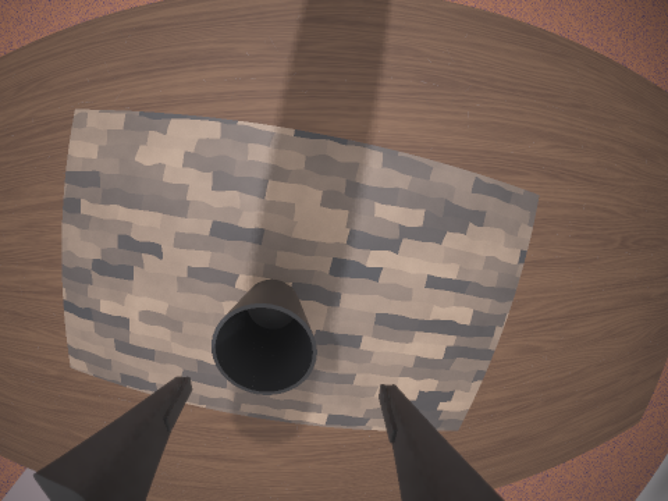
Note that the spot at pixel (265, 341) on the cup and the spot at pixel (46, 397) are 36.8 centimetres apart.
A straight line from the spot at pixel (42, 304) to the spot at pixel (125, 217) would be 17.7 centimetres long.
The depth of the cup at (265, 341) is 29.5 centimetres.
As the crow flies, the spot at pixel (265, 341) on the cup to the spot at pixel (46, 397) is 36.8 centimetres.
